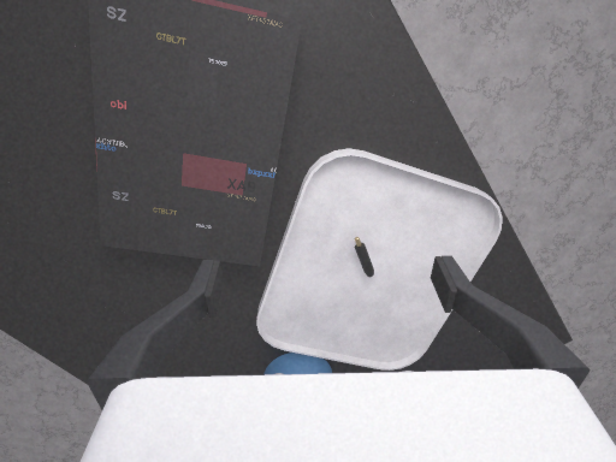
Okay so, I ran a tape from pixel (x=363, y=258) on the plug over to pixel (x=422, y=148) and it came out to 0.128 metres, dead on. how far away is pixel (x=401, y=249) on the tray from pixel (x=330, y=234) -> 0.083 metres
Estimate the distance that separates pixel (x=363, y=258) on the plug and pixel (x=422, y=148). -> 0.128 metres
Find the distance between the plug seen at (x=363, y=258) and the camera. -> 0.417 metres
